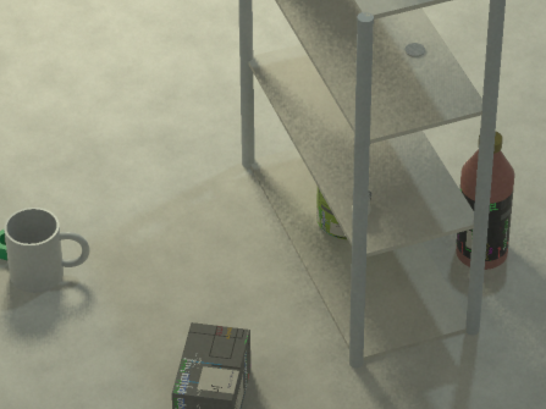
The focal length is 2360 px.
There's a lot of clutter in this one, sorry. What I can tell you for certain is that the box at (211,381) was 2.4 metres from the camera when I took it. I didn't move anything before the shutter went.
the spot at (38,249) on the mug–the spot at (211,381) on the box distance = 0.27 metres
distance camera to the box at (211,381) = 2.4 metres
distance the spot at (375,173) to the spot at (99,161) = 0.4 metres
